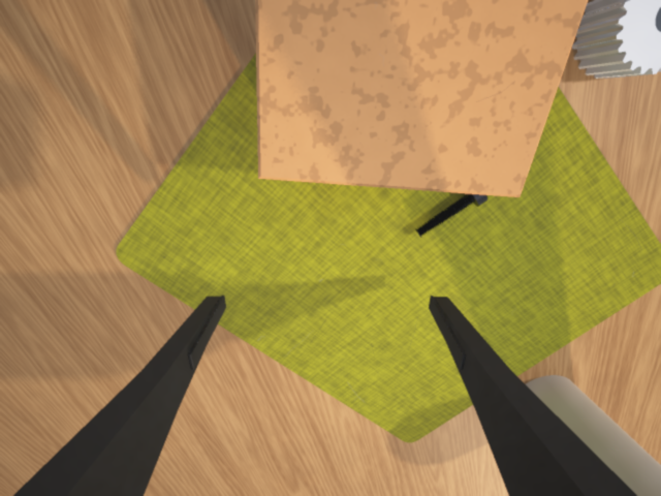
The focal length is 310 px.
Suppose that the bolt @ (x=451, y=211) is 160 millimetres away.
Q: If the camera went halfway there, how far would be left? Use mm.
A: 80
